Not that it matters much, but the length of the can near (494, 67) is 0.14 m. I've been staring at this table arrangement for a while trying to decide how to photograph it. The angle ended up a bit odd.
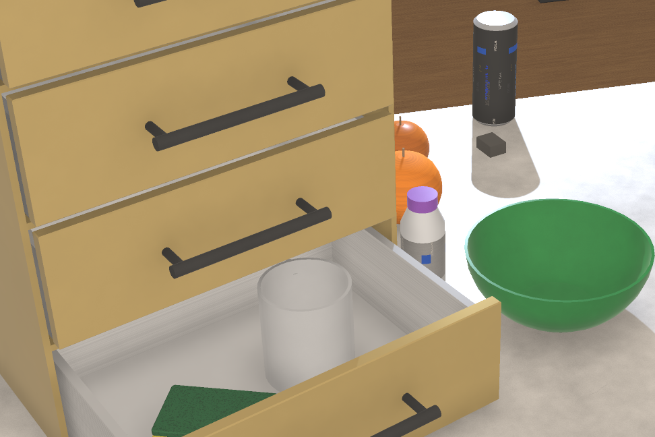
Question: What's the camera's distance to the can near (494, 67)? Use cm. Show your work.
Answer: True size = 14.0 cm (your figure)
Endpoints: (494, 125), (495, 11)
Apparent size = sqrt((495 - 494)^2 + (125 - 11)^2) = 114 px
Focal length: about 1320 px
Depth = focal length * true size / apparent size = 1320 * 14.0 / 114 = 162.1 cm
